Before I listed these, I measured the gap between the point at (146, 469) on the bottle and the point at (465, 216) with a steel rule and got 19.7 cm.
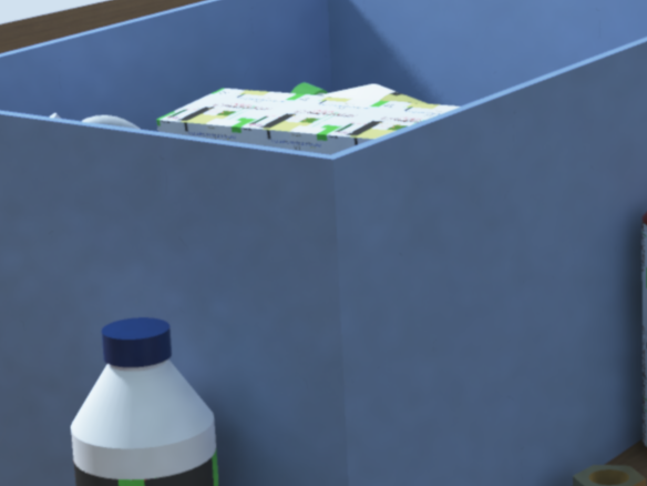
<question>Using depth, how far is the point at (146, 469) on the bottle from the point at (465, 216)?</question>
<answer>19.7 cm</answer>
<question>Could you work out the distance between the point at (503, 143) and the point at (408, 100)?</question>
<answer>22.2 cm</answer>
